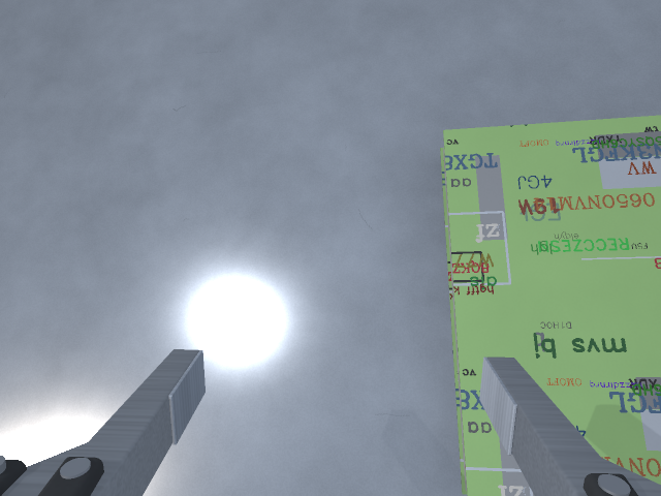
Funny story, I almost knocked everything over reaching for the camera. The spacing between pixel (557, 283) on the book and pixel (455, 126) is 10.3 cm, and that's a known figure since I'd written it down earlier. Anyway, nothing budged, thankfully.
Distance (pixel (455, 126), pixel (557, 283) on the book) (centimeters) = 10.3
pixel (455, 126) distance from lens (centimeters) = 25.3
